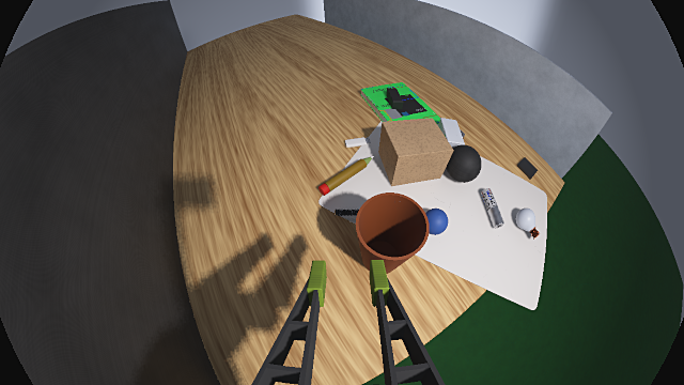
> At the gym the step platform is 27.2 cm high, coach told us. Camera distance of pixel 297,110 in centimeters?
51 cm.
